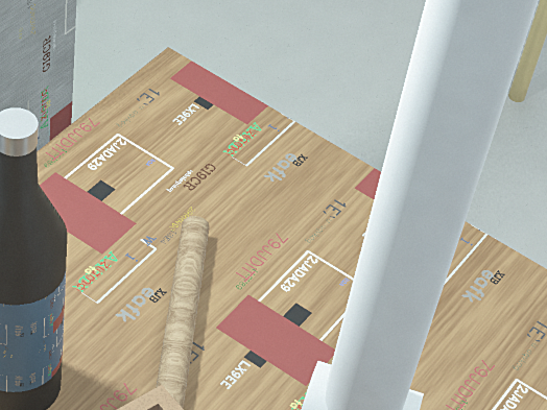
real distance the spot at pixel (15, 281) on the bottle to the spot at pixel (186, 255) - 26.4 cm.
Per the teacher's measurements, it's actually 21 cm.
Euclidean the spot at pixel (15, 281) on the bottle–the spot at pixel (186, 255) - 21 cm.
